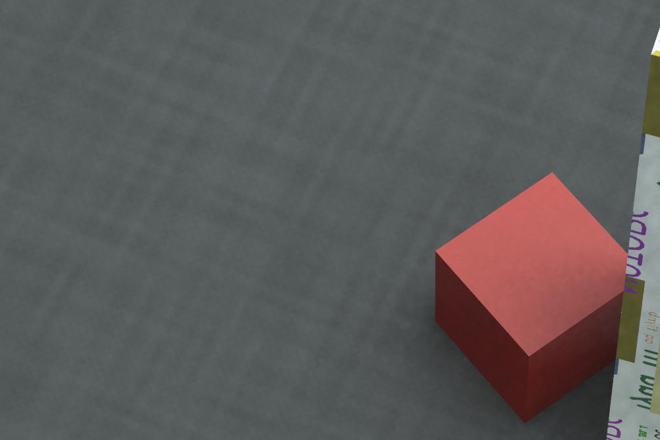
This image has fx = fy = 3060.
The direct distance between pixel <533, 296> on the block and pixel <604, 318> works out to 2.1 cm.
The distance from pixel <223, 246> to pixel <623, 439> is 13.1 cm.
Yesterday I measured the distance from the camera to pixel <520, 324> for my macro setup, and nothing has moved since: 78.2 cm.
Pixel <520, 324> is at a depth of 78.2 cm.
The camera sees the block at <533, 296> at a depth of 78.6 cm.
